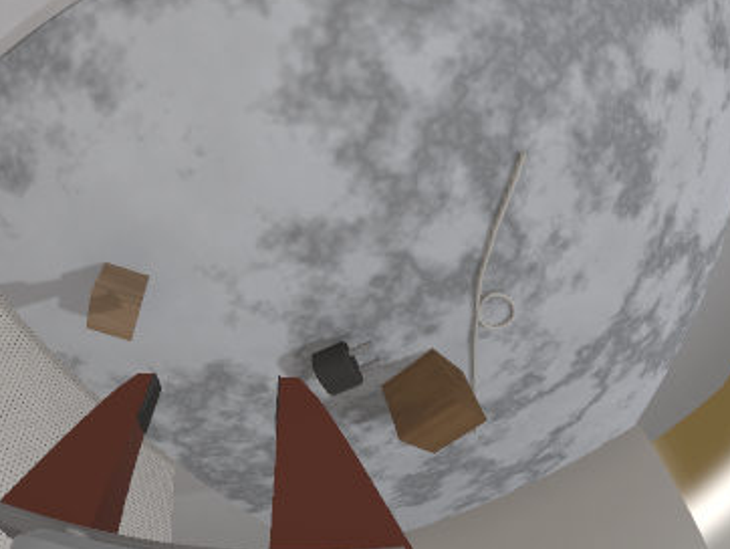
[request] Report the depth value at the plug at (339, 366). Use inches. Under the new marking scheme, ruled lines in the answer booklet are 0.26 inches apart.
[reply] 9.1 inches
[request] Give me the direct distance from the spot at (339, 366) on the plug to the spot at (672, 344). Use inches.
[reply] 19.5 inches
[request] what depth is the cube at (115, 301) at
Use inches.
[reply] 6.4 inches
